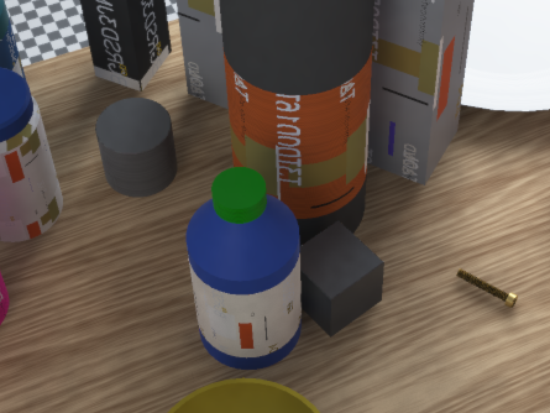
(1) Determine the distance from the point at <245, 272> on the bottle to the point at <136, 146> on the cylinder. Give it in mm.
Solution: Approximately 170 mm.
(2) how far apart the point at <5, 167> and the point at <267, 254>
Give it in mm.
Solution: Approximately 188 mm.
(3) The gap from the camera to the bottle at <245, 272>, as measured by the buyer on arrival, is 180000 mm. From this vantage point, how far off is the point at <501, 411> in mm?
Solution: Approximately 744 mm.
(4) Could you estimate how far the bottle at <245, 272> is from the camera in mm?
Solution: It looks closer to 689 mm, so I'd double-check that 180000 mm.
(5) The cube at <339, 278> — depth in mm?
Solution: Approximately 755 mm.
